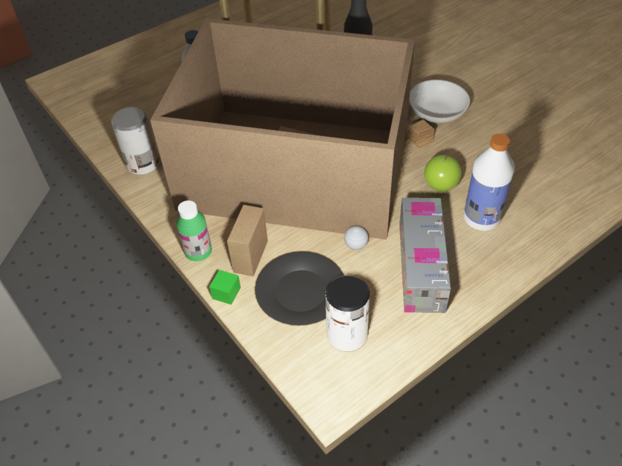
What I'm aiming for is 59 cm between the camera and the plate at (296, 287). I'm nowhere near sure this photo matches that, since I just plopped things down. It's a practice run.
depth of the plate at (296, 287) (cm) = 116.2
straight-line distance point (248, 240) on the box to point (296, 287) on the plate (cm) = 11.9
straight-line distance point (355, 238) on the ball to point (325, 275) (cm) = 8.4
